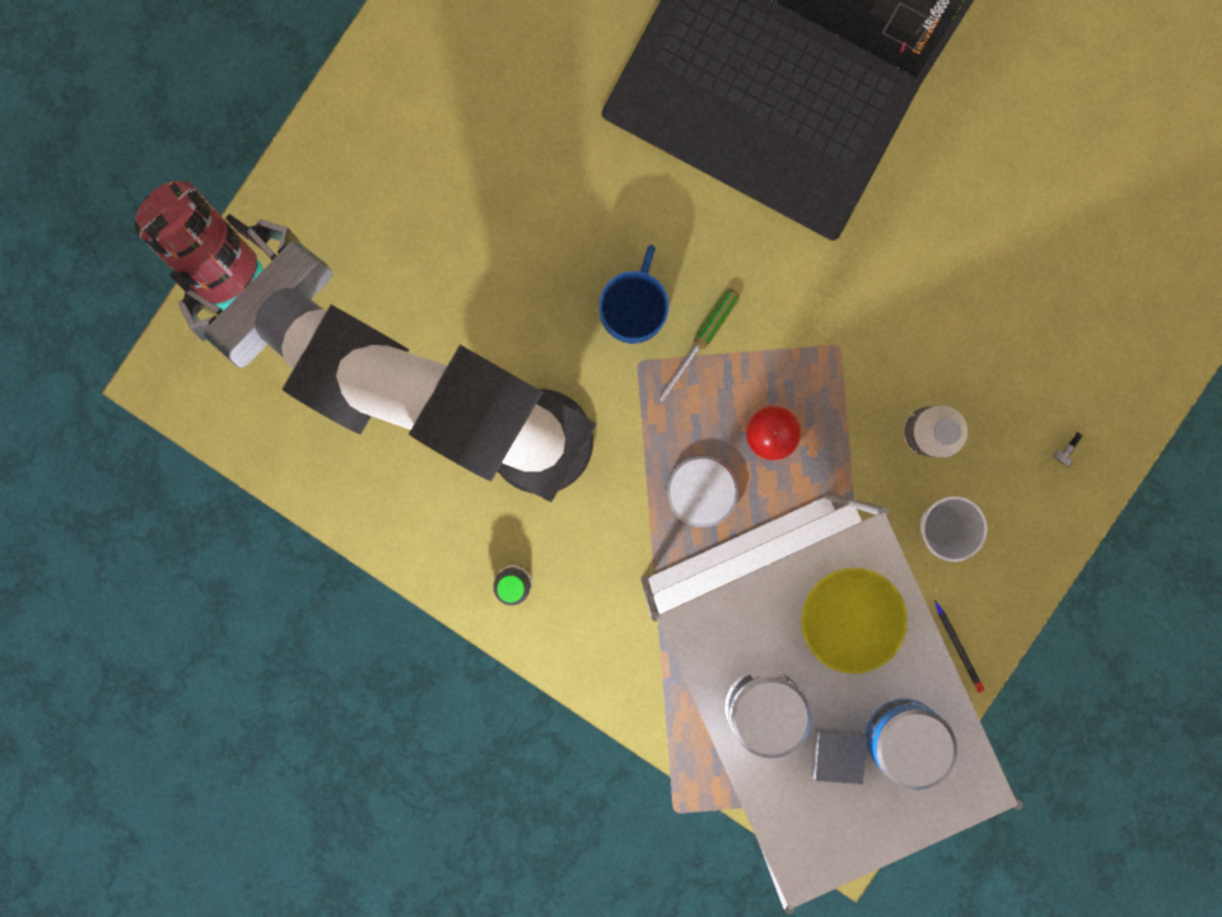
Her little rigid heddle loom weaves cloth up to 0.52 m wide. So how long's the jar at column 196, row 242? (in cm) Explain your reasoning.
Depth ≈ 298.6 cm
Edge pixels: (149, 194), (244, 288)
Span in the image = √((244 - 149)² + (288 - 194)²) = 134 px
Focal length ≈ 2670 px
True span = depth · span in the image / focal length = 298.6 · 134 / 2670 = 15.0 cm
